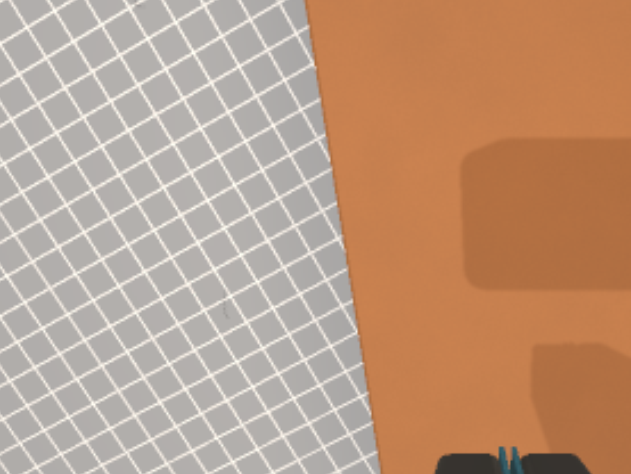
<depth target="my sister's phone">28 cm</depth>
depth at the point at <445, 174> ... 19 cm
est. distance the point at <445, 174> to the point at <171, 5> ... 9 cm
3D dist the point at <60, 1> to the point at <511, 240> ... 14 cm
